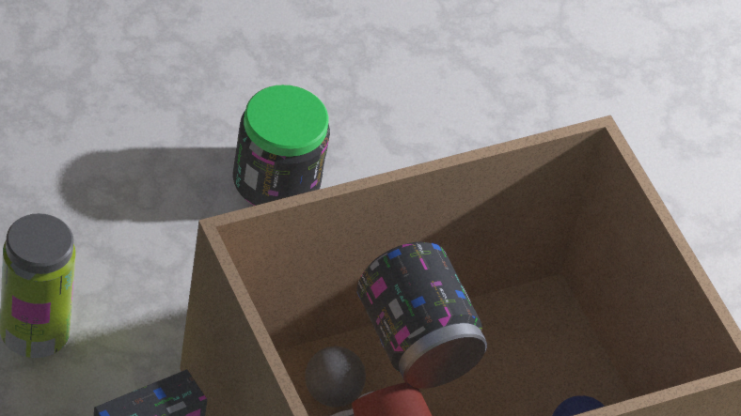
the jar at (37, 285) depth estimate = 8.3 ft
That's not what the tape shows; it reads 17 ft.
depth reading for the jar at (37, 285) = 17 ft
